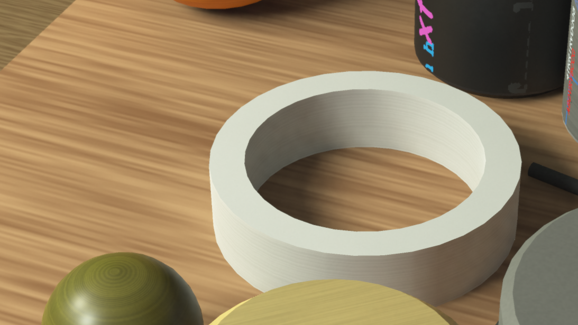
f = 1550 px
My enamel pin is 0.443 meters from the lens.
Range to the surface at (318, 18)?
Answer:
about 0.604 meters
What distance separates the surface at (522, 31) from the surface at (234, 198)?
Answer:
about 0.127 meters
